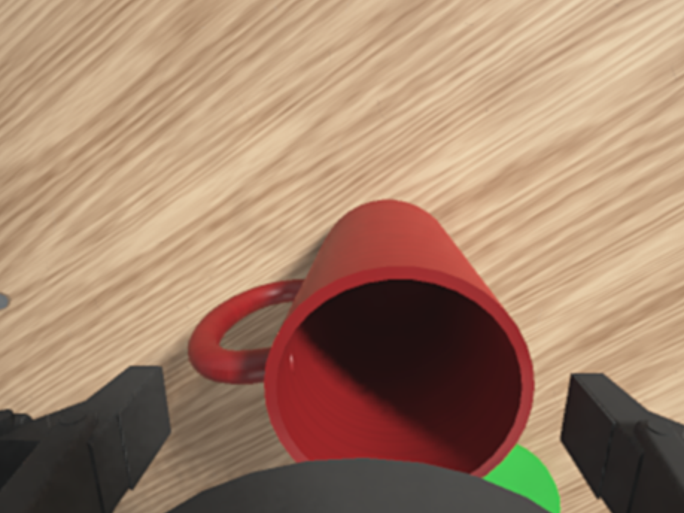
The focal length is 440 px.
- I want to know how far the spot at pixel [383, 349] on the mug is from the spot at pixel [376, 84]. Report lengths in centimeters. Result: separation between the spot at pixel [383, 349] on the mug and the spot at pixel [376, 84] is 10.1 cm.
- 10.1 cm
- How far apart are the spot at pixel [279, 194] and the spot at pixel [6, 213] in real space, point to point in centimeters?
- approx. 11.6 cm
